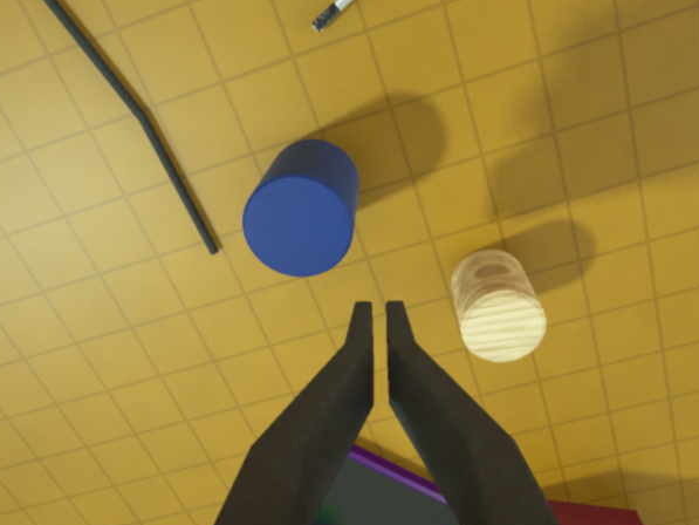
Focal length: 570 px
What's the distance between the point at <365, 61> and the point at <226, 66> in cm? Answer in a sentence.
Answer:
The distance from the point at <365, 61> to the point at <226, 66> is 4.4 cm.
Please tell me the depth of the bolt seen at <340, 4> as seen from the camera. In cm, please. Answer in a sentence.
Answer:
The bolt seen at <340, 4> is at a depth of 16.5 cm.
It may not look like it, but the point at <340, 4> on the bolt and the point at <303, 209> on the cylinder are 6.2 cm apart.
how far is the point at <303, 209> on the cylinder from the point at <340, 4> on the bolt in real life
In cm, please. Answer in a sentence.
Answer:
The distance from the point at <340, 4> on the bolt to the point at <303, 209> on the cylinder is 6.2 cm.
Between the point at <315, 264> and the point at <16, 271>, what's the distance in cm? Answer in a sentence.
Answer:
Between the point at <315, 264> and the point at <16, 271>, the distance is 12.5 cm.
